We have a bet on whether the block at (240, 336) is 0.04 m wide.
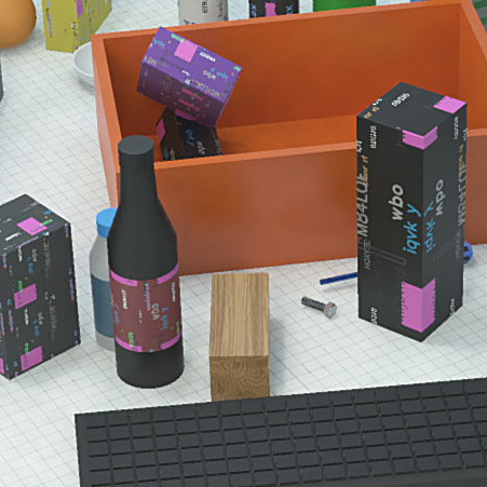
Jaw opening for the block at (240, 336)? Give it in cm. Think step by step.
Depth ≈ 206.1 cm
Edges: (210, 336), (269, 336)
Size in the image = 269 − 210 = 59 px
Focal length ≈ 2400 px
Physical size = depth × size in the image ÷ focal length = 206.1 × 59 ÷ 2400 = 5.1 cm
